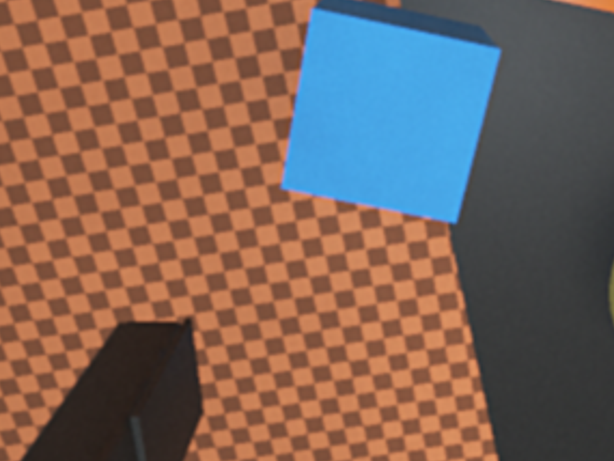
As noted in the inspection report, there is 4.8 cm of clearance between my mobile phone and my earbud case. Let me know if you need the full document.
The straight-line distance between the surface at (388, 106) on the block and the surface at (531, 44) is 7.7 cm.
